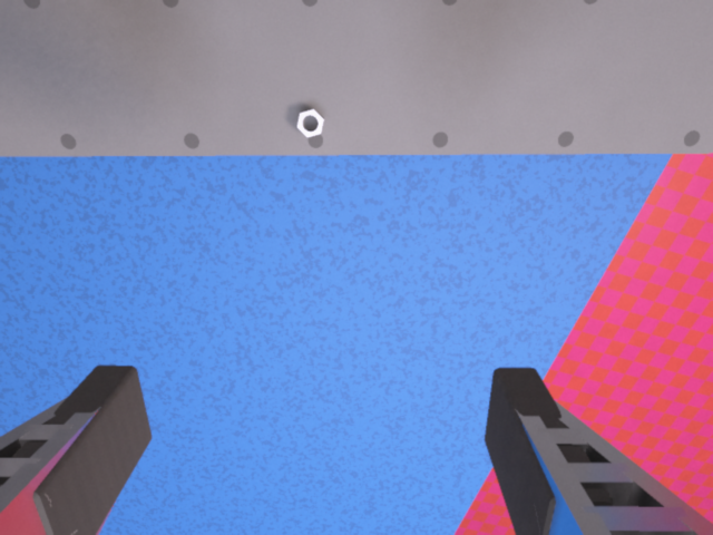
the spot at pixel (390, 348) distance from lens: 23.7 cm.
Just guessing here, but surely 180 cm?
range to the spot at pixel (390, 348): 23.7 cm.
